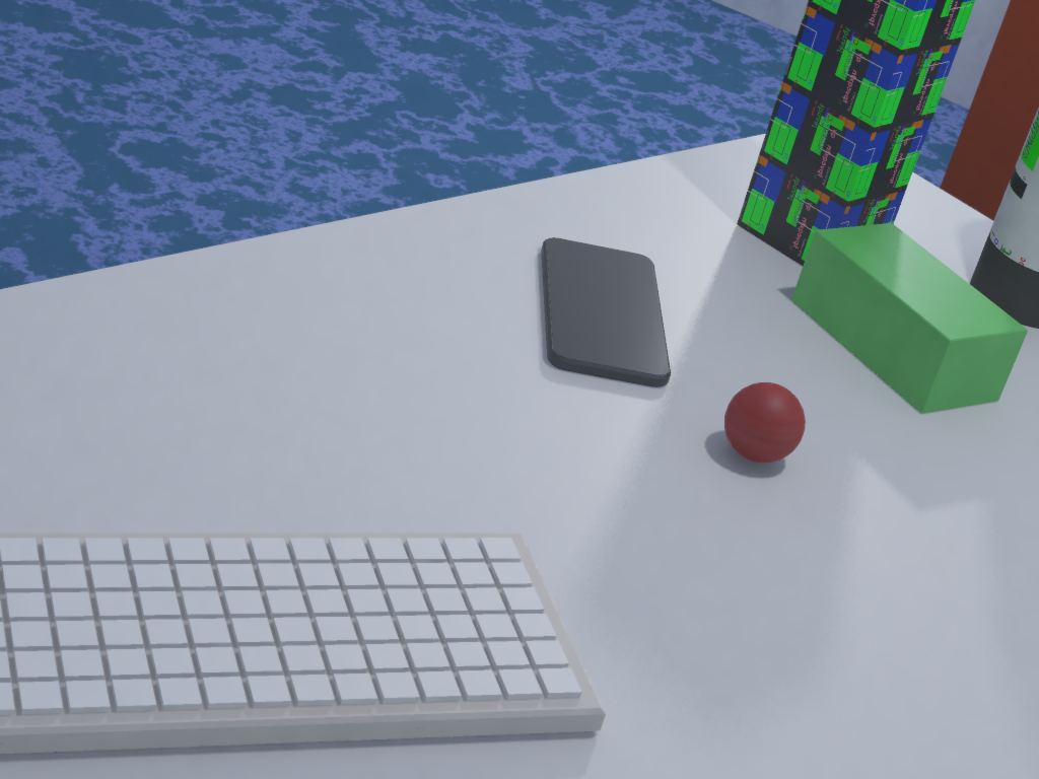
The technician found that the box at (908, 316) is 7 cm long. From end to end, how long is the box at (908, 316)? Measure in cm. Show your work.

True span ≈ 7.0 cm, as given
So the length is 7.0 cm.
